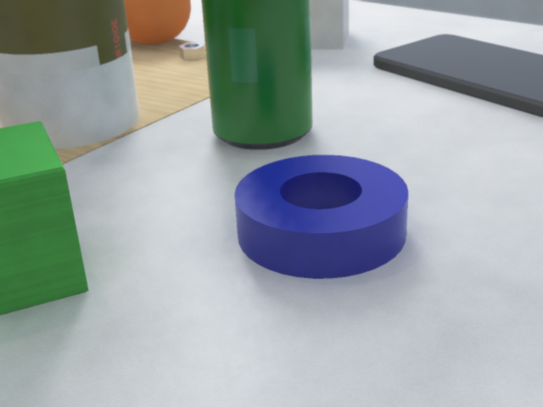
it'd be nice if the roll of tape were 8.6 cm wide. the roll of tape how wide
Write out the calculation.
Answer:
Distance ≈ 27.3 cm
Opposite edges: (236, 216), (406, 216)
Span in pixels = 406 − 236 = 170 px
Focal length ≈ 730 px
Physical span = distance × span in pixels / focal length = 27.3 × 170 / 730 = 6.4 cm
